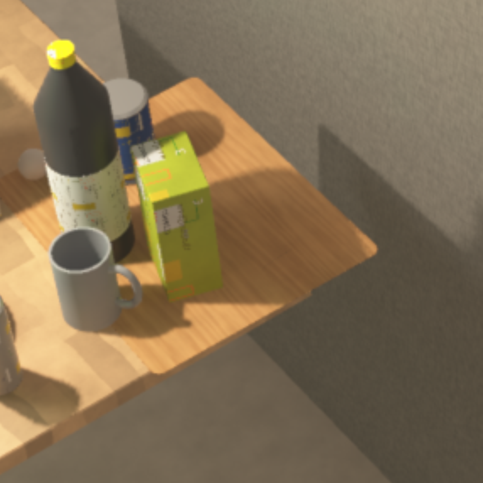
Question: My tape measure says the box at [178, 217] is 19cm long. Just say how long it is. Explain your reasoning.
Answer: Actual size ≈ 19.0 cm (from the question)
So the length is 19.0 cm.
